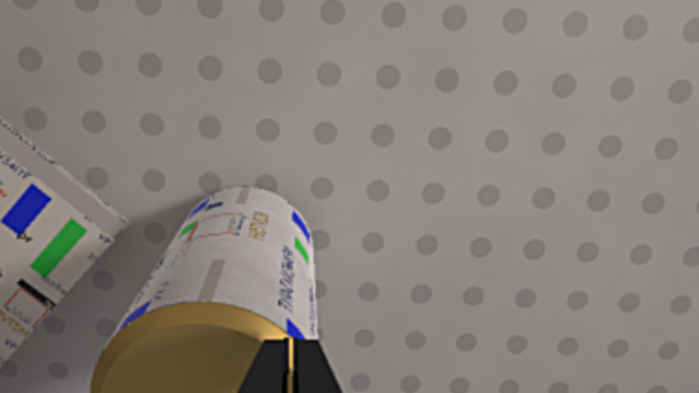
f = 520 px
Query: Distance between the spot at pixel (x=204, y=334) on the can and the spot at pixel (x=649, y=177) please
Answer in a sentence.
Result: My estimate is 9.1 inches.
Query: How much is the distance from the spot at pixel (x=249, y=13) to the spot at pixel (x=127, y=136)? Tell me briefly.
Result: Roughly 3.2 inches.
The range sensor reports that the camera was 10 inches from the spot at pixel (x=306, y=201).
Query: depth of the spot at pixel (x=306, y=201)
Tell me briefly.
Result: According to the information above, 10 inches.
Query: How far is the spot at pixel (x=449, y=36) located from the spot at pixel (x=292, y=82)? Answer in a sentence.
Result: It comes to 2.9 inches.
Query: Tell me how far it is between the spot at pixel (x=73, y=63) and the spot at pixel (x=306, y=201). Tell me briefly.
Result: Straight line: 4.9 inches.
